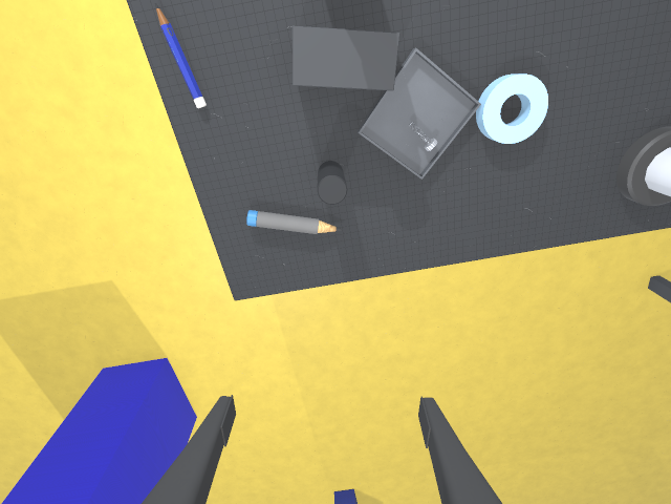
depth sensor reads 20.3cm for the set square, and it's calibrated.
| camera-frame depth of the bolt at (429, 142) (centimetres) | 39.1 |
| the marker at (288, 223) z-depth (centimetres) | 42.1 |
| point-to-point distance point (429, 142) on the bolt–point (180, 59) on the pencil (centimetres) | 26.9 |
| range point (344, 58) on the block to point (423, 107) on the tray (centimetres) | 12 |
